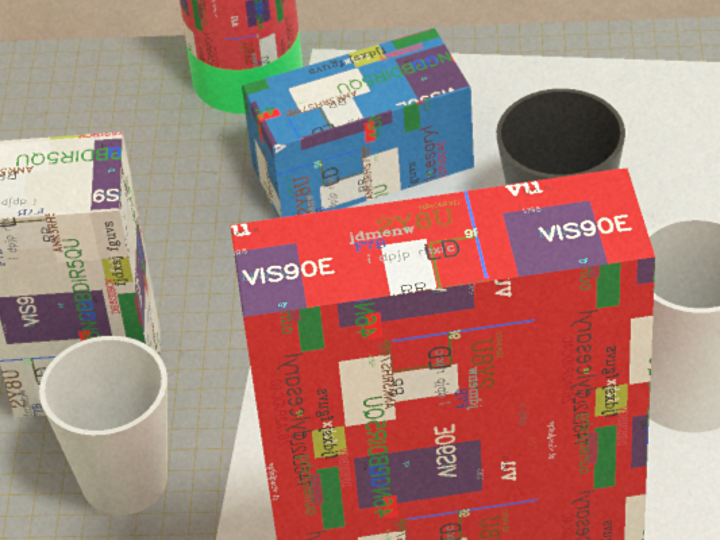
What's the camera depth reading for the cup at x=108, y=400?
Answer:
53.2 inches
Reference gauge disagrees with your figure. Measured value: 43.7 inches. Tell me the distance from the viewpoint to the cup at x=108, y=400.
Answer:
43.7 inches
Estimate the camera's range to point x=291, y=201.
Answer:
47.8 inches
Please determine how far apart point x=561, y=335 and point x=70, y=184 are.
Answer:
11.2 inches
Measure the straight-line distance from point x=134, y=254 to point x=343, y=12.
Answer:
22 inches
